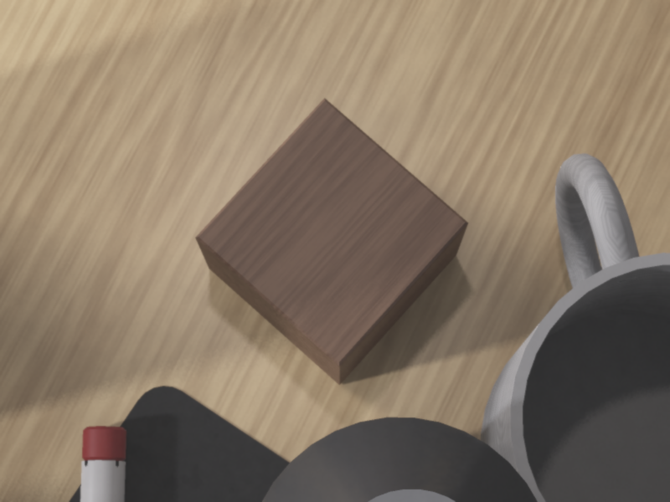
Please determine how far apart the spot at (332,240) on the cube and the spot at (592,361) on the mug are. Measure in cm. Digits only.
9.6
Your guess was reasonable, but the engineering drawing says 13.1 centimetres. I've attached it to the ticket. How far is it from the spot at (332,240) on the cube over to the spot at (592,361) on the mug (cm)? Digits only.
13.1
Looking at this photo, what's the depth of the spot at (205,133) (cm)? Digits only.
74.8
